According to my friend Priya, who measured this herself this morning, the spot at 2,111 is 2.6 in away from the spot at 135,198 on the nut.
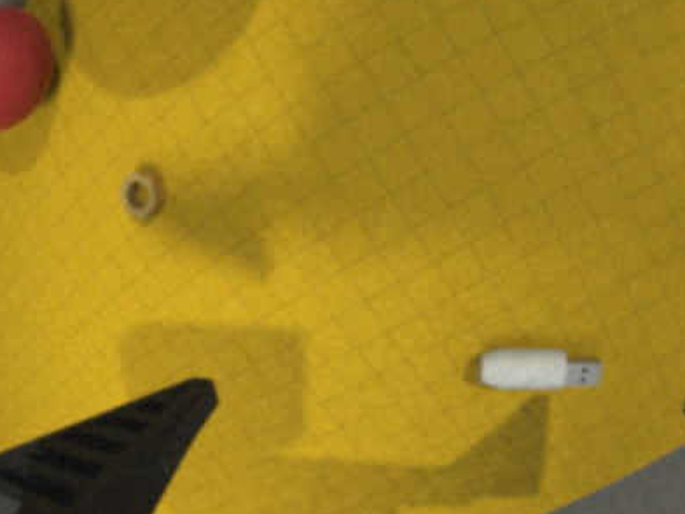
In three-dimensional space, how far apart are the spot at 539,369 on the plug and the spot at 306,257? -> about 3.7 in
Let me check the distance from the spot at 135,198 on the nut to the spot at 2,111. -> 2.6 in
